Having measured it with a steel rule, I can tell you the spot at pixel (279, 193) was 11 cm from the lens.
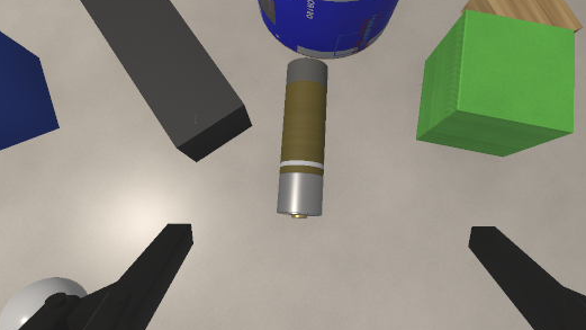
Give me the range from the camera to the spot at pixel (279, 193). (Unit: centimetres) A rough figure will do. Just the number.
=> 11
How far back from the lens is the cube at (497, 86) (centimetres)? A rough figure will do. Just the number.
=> 9
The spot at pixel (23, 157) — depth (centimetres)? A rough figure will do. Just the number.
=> 12
